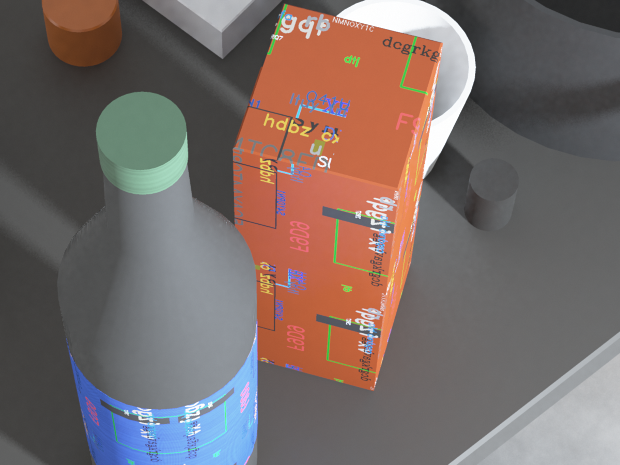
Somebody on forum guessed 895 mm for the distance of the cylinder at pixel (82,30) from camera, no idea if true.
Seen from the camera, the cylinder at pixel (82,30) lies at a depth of 1009 mm.
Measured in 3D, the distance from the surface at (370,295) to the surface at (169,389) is 128 mm.
